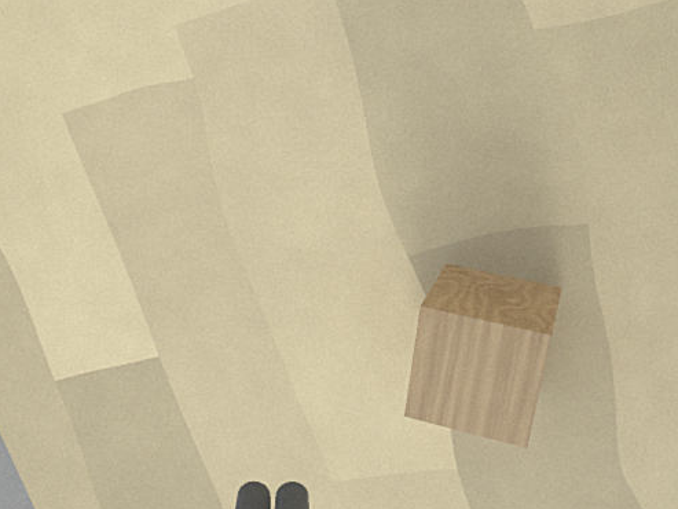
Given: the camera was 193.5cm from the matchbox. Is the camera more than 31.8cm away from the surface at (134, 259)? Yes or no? no
